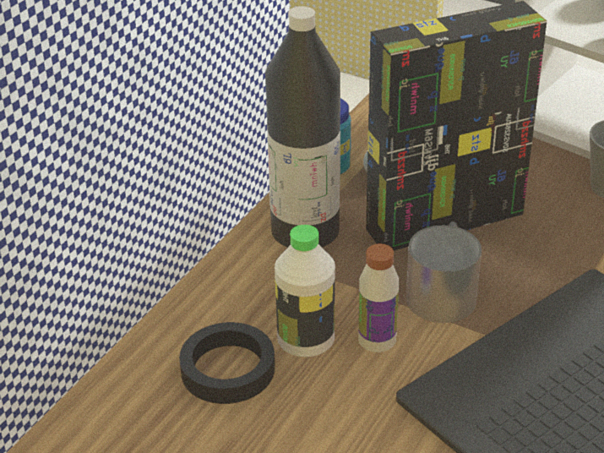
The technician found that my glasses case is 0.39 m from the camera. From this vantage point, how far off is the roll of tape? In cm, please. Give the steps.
True span ≈ 10.1 cm
Edge pixels: (180, 365), (274, 360)
Span in the image = √((274 − 180)² + (365 − 360)²) = 94 px
Focal length ≈ 1180 px
Distance from the camera = focal length × true span / span in the image = 1180 × 10.1 / 94 = 126.8 cm
